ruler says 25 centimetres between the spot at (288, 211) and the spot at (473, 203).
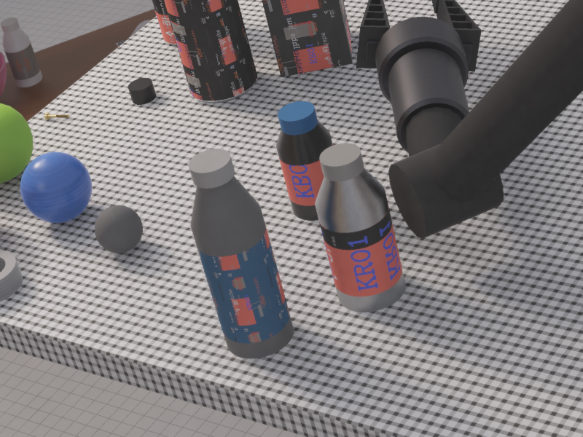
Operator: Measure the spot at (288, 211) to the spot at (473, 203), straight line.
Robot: 25 centimetres.
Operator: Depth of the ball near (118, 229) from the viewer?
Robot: 157.5 centimetres.
